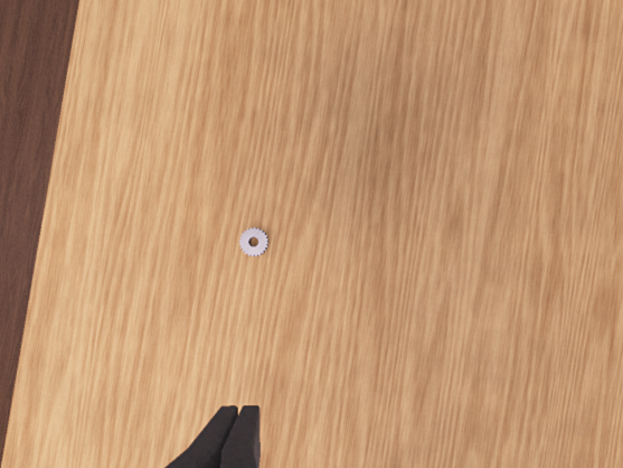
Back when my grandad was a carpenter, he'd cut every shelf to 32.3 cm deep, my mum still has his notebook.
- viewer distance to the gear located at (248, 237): 39.6 cm.
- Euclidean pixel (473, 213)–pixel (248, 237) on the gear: 19.4 cm.
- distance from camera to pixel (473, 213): 40.2 cm.
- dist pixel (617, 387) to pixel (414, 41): 34.6 cm.
